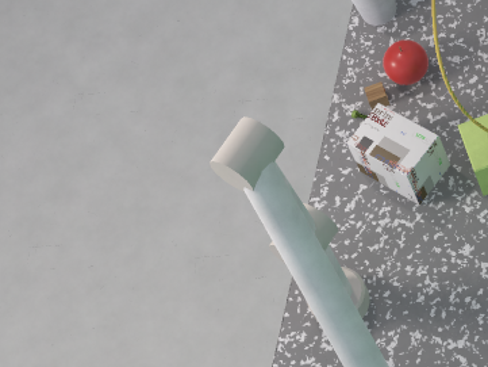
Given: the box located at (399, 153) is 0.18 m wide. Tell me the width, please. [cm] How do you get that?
True size ≈ 18.0 cm (your figure)
There's nothing to calculate: the width is 18.0 cm.
